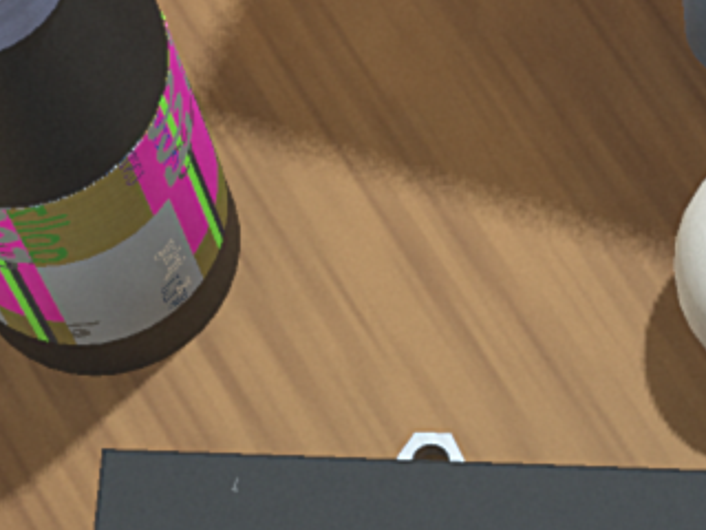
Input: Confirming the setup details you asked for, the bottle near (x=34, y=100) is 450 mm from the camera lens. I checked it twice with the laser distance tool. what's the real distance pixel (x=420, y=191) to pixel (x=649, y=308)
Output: ~38 mm
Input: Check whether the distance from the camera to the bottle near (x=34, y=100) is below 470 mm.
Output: yes
